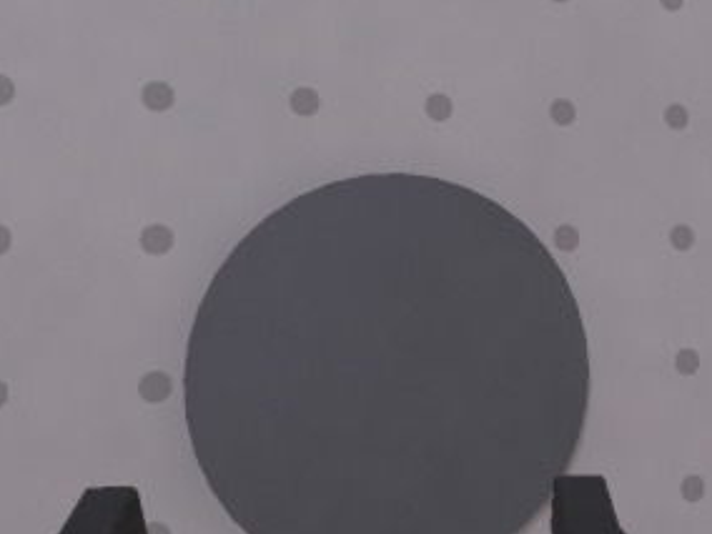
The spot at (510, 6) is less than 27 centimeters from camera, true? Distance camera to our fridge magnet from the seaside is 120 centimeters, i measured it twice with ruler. Yes.
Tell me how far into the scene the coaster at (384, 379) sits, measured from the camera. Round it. 16 centimeters.
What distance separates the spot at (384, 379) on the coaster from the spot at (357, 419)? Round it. 1 centimeter.
